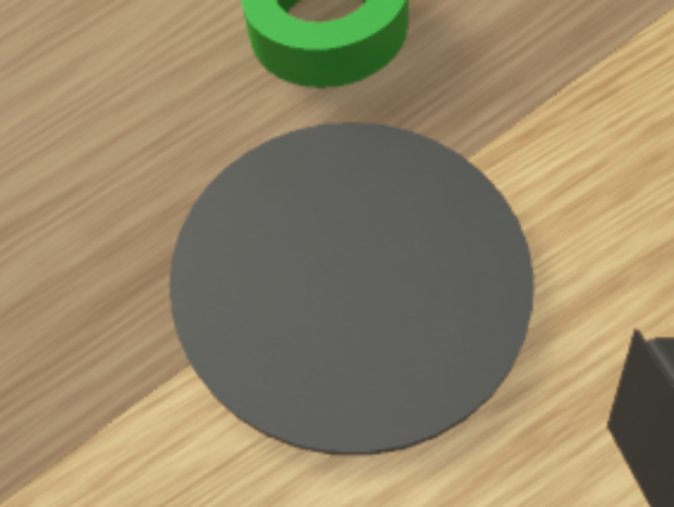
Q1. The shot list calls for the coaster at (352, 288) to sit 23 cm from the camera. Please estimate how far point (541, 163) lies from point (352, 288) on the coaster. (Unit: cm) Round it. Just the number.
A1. 7

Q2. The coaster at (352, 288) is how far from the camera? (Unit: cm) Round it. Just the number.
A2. 22

